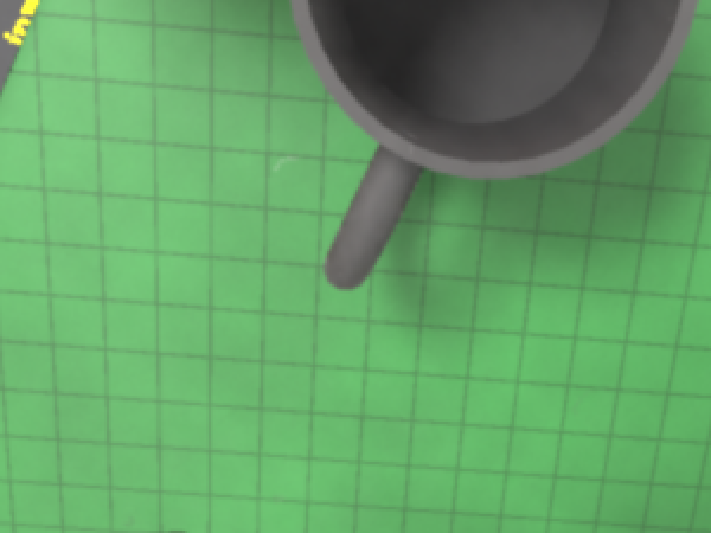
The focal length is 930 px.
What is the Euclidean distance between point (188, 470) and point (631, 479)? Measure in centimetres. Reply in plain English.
It comes to 13.1 cm.
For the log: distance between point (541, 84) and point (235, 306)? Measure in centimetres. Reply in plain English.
Roughly 10.2 cm in a straight line.
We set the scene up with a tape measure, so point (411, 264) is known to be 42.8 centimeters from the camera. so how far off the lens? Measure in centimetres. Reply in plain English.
The depth is 42.8 cm.
